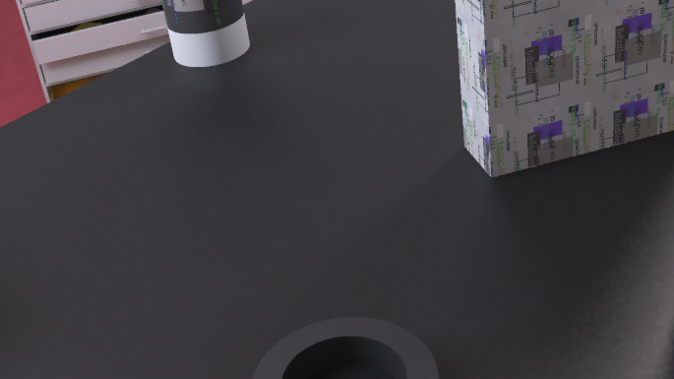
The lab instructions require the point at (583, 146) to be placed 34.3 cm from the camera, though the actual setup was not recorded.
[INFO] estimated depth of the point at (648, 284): 65.4 cm
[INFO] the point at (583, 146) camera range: 79.2 cm
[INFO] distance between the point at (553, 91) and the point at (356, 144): 18.5 cm
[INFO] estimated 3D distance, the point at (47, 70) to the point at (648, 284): 243.4 cm
